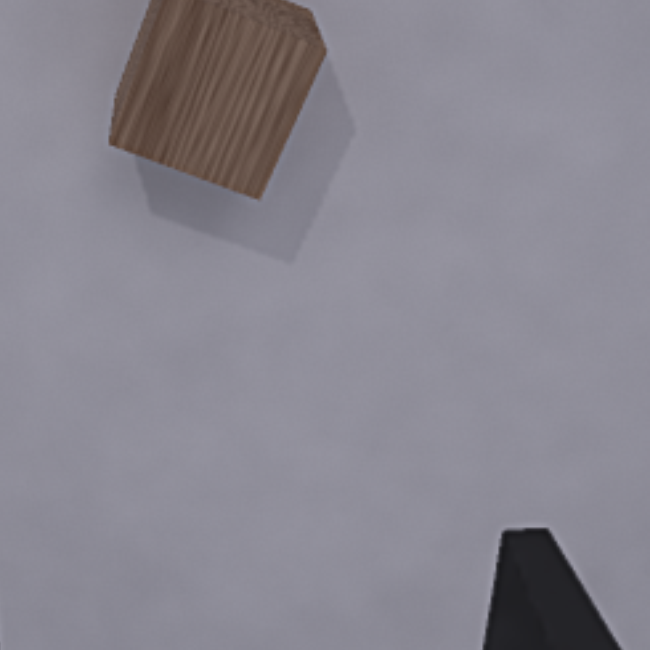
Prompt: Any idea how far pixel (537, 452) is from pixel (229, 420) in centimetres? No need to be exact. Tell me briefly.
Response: approx 9 cm

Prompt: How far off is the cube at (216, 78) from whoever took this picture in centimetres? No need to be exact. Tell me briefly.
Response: 29 cm from the camera.

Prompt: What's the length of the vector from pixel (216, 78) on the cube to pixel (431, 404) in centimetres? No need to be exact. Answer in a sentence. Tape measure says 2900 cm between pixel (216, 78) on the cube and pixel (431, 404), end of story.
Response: I think there's been a mix-up: it looks like 13 cm, not 2900 cm.

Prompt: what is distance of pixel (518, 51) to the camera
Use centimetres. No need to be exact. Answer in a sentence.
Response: That's 33 cm.

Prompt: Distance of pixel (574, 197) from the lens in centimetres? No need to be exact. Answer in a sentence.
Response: That's 35 cm.

